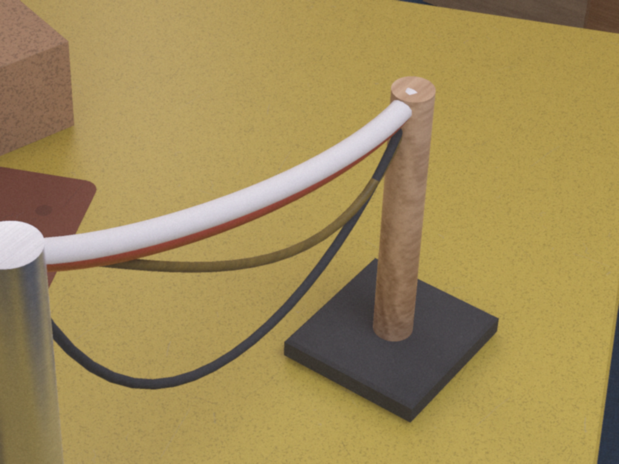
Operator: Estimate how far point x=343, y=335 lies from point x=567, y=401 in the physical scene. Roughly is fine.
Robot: 0.14 meters
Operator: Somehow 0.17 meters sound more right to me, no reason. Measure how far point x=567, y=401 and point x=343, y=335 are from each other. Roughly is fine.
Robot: 0.14 meters
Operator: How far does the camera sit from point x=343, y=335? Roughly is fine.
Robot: 1.04 meters
